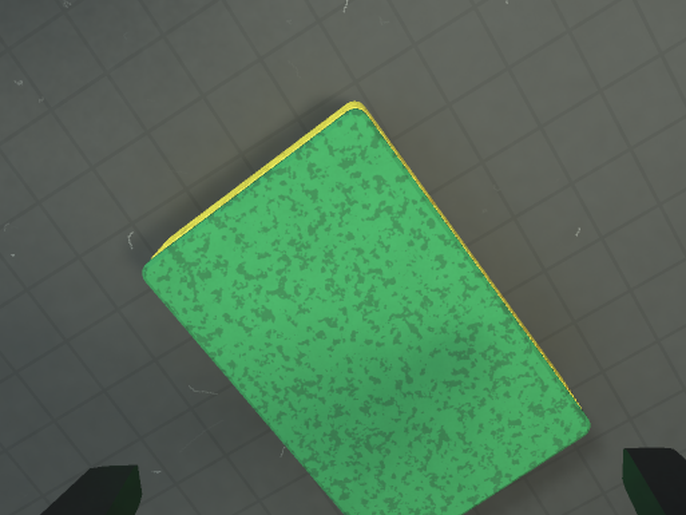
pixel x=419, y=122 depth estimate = 20.9 cm
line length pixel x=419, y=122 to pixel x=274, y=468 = 10.6 cm
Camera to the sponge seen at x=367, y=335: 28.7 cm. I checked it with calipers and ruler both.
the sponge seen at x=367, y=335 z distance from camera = 28.7 cm
